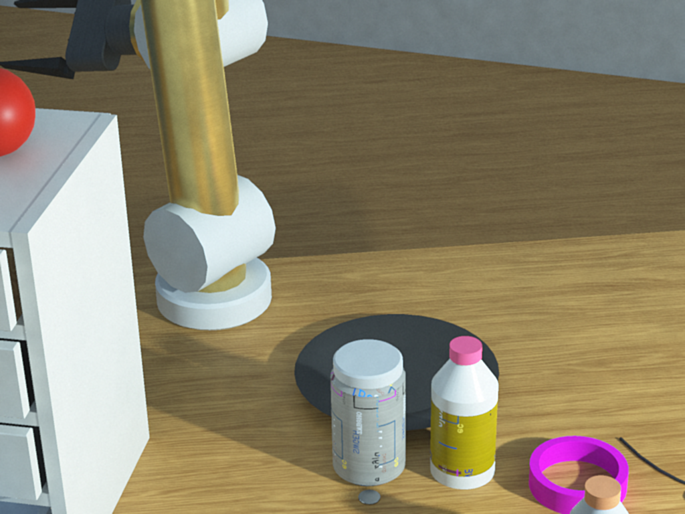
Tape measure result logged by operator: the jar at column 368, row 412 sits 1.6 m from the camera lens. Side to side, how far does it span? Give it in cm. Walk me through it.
Distance = 160.0 cm, as given
Endpoints: (332, 412), (405, 412)
Span in the image = 405 - 332 = 73 px
Focal length: about 1520 px
True span = distance * span in the image / focal length = 160.0 * 73 / 1520 = 7.7 cm
